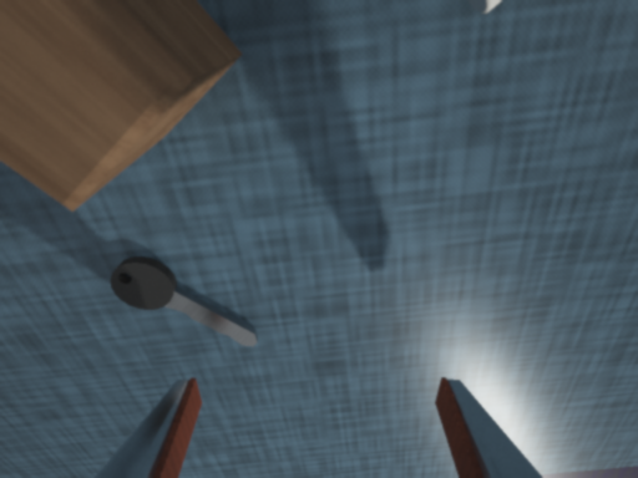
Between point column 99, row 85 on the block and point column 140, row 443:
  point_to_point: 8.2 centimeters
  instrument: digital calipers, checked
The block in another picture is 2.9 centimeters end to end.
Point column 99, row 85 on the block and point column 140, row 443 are 8.2 centimeters apart.
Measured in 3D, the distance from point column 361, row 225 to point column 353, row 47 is 4.5 centimeters.
